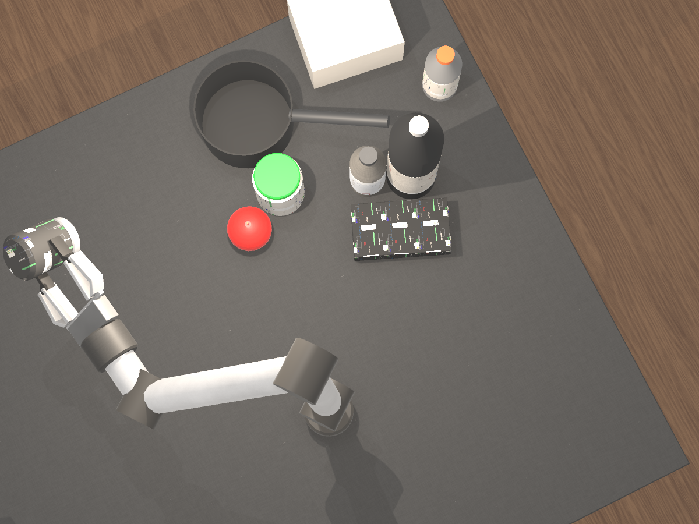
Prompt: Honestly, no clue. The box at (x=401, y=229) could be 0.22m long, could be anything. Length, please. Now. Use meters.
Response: ~0.17m

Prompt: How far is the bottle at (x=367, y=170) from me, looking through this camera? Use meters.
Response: ~2.33m

